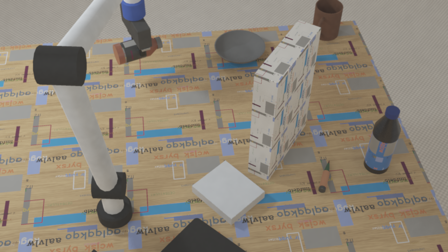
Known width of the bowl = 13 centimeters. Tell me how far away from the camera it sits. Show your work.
Real span = 13.0 cm (as stated)
Opposite edges: (214, 46), (265, 46)
Span in the image = 265 - 214 = 51 px
Focal length: about 590 px
Depth = focal length * real span / span in the image = 590 * 13.0 / 51 = 150.4 cm
